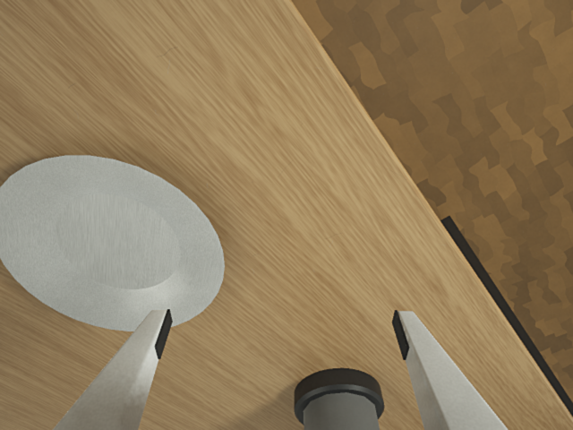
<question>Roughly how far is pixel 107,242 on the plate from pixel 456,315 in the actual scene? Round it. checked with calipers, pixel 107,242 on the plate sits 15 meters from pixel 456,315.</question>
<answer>15 meters can't be right. It looks like about 0.29 meters.</answer>
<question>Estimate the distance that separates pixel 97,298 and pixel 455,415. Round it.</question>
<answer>0.27 meters.</answer>
